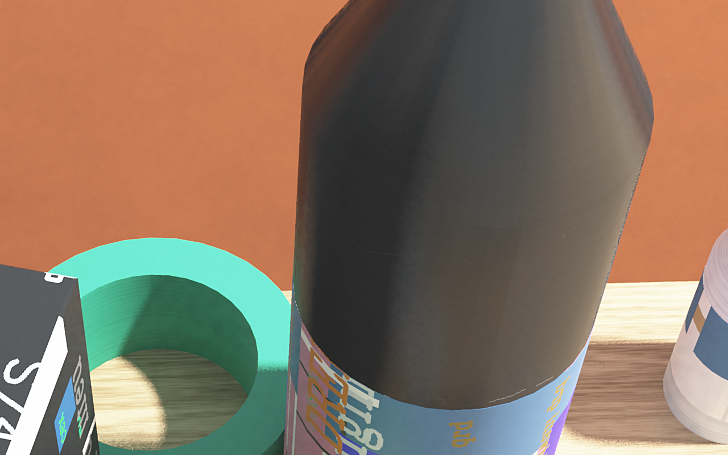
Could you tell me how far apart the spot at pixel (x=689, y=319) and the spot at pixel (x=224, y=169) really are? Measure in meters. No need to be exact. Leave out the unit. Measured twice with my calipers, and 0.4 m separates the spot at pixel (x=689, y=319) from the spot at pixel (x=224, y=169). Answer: 0.4
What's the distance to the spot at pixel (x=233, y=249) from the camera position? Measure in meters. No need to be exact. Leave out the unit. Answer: 0.89
